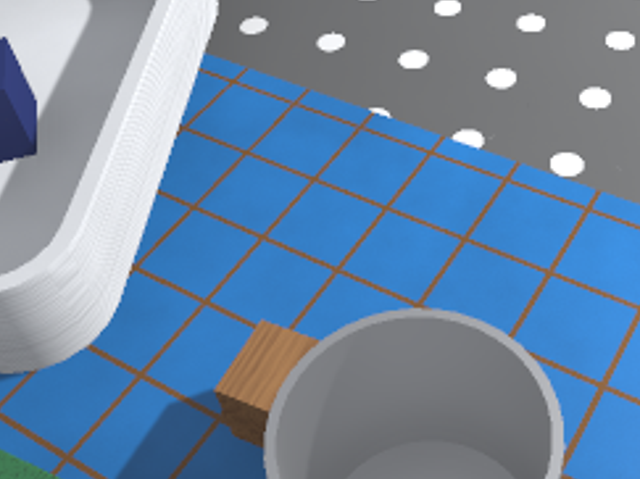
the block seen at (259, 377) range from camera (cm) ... 31.3
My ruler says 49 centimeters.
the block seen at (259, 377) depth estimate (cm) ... 49
